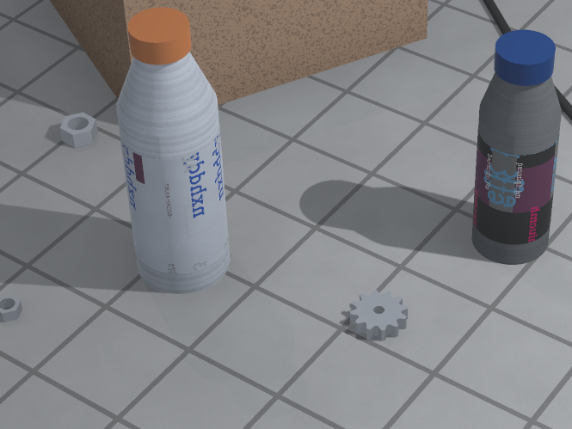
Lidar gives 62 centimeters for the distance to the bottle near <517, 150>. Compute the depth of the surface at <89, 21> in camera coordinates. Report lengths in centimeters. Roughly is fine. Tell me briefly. 75 centimeters from the camera.
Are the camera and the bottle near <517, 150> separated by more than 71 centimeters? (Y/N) N
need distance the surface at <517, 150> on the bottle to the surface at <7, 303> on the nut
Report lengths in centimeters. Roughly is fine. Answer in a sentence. It comes to 21 centimeters.
